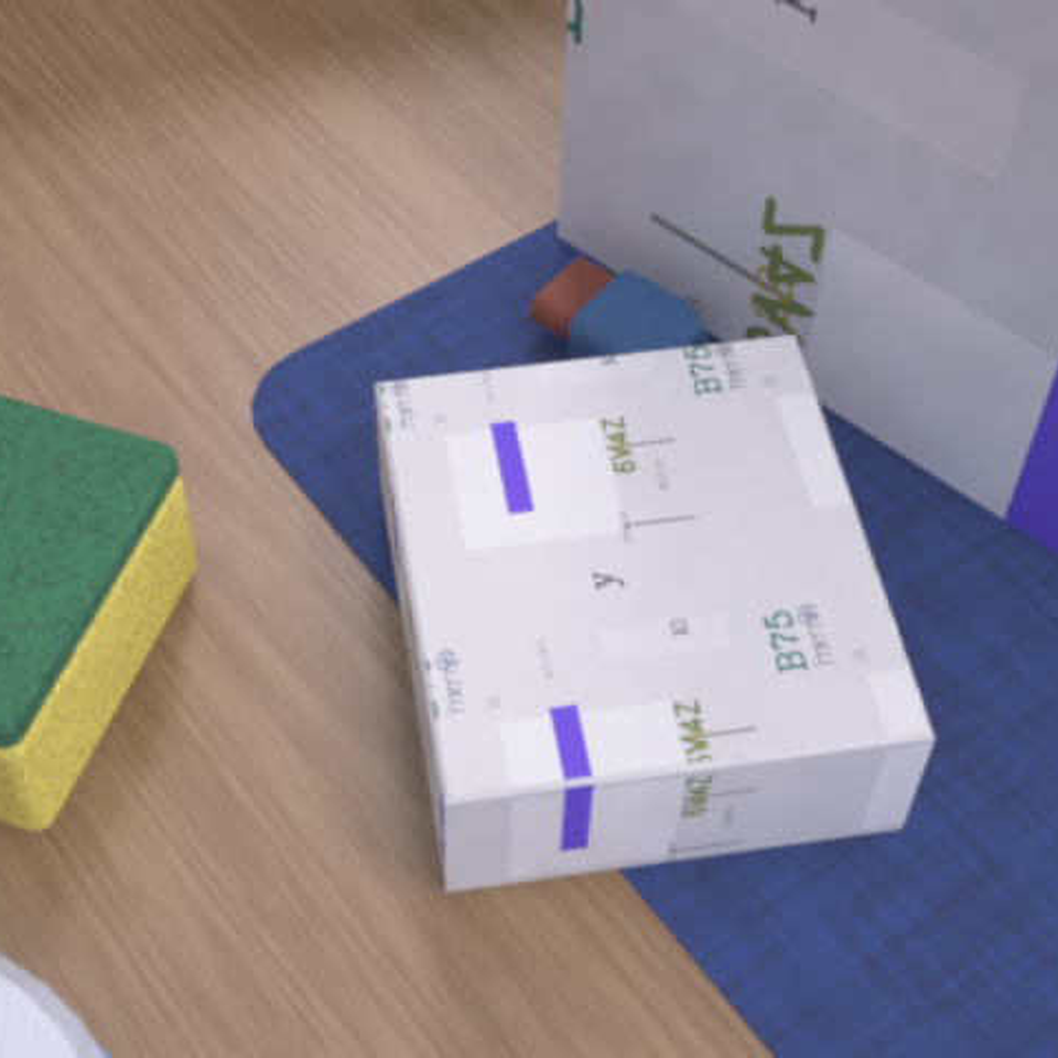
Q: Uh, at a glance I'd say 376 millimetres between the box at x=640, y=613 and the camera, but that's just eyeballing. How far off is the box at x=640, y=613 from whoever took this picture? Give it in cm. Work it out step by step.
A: Physical size ≈ 7.0 cm
Edge pixels: (407, 638), (876, 573)
Size in pixels = √((876 − 407)² + (638 − 573)²) = 473 px
Focal length ≈ 1930 px
Distance = focal length × physical size / size in pixels = 1930 × 7.0 / 473 = 28.6 cm
